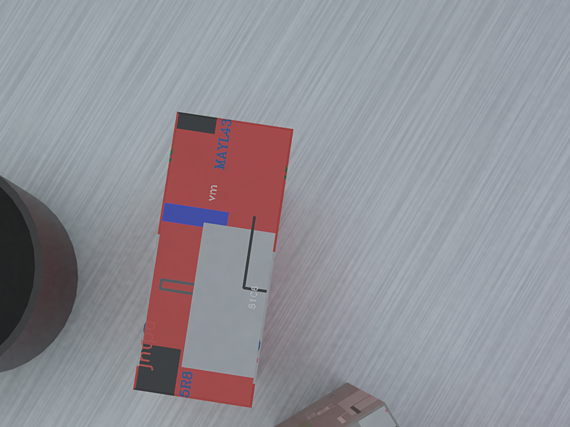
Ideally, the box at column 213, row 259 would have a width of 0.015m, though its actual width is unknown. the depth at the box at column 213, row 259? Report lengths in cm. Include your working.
Actual size ≈ 3.8 cm
Edge pixels: (155, 250), (272, 268)
Size in the image = √((272 - 155)² + (268 - 250)²) = 118 px
Focal length ≈ 1320 px
Depth = focal length × actual size / size in the image = 1320 × 3.8 / 118 = 42.5 cm
